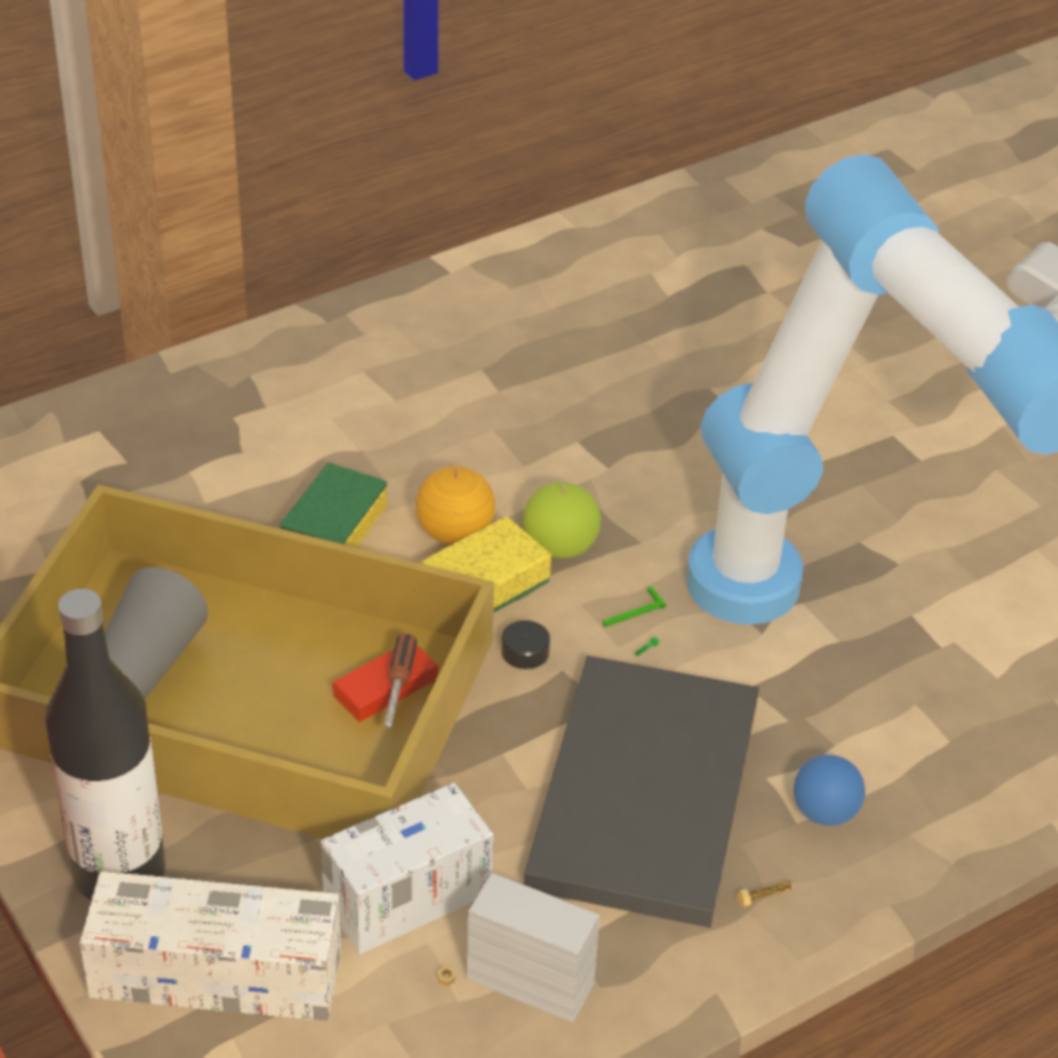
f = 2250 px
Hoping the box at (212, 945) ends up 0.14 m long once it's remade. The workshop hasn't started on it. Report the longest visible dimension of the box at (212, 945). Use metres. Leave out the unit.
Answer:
0.19
